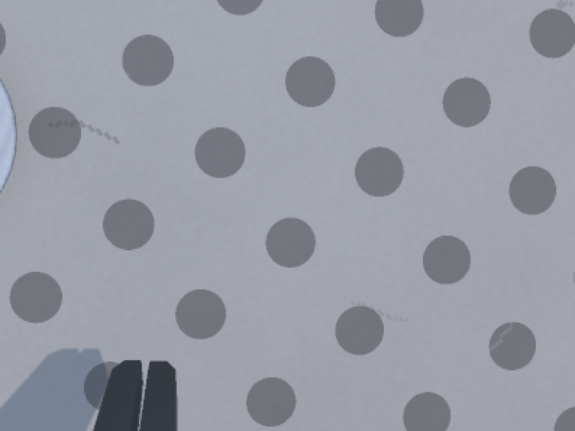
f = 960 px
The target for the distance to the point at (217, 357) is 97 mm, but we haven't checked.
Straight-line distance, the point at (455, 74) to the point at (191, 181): 35 mm.
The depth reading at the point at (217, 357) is 115 mm.
